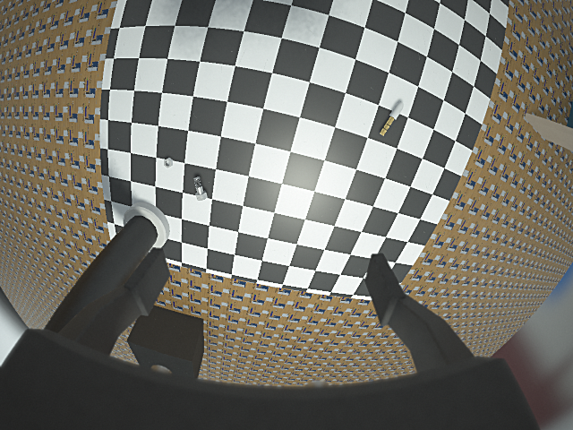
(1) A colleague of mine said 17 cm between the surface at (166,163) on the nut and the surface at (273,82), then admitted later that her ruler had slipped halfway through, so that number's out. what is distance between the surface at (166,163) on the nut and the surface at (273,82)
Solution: about 19.4 cm
